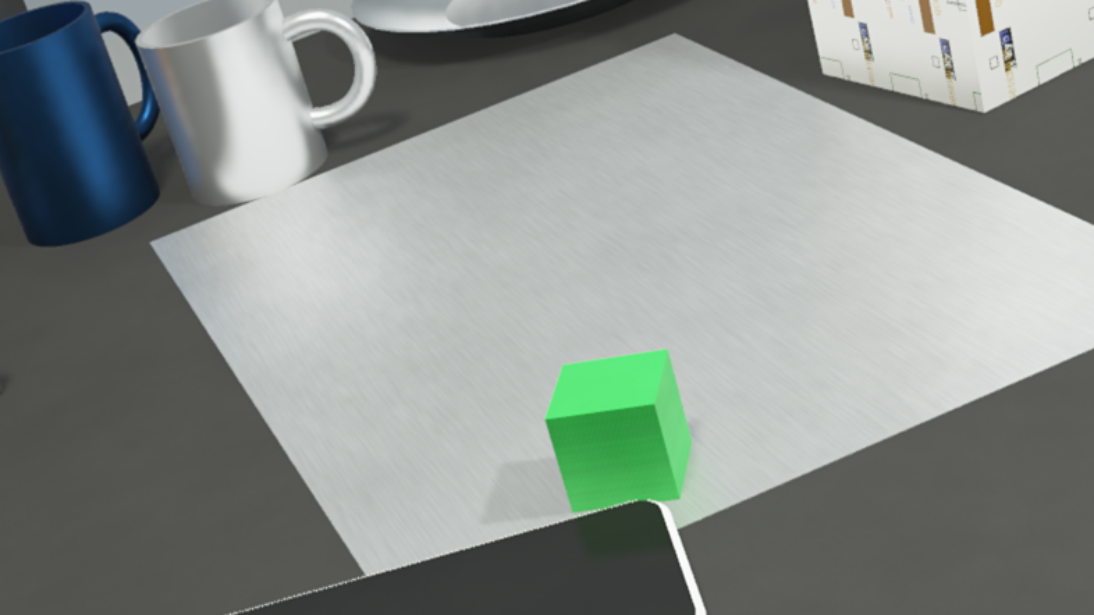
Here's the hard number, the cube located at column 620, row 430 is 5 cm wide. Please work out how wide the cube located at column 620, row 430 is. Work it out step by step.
True size = 5.0 cm, as given
So the width is 5.0 cm.
